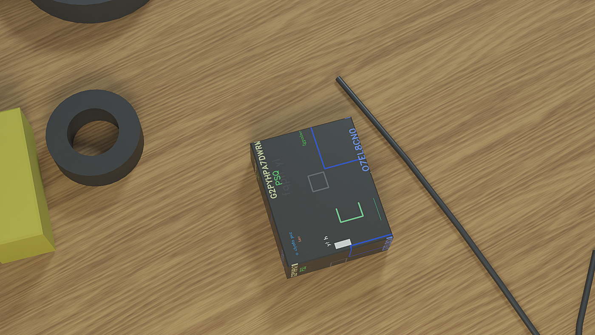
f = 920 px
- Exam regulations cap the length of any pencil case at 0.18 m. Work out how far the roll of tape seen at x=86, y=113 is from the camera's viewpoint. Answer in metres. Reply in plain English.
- About 0.577 m from the camera.
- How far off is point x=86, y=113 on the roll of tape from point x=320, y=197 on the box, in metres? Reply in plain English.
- Close to 0.158 m.
